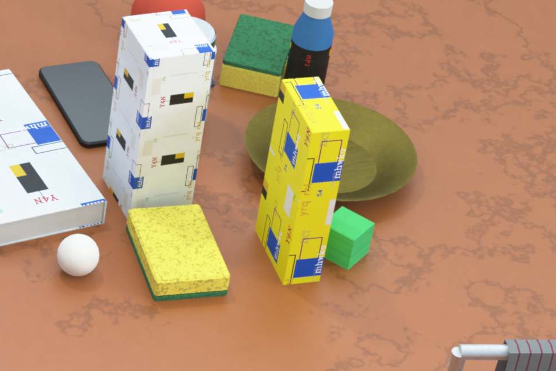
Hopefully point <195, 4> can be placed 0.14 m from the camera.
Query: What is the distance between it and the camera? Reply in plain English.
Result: About 2.34 m.
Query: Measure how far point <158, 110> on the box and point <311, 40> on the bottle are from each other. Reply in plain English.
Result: That's roughly 0.29 m.
